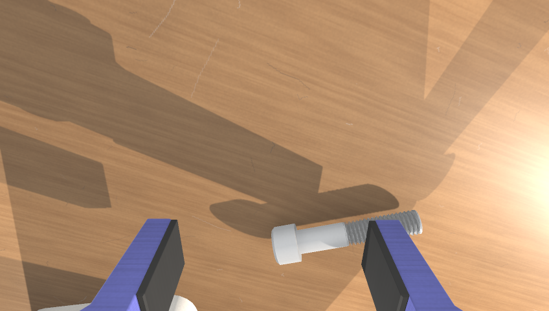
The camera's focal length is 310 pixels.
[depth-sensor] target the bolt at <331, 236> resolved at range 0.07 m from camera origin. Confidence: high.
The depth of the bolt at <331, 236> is 0.07 m.
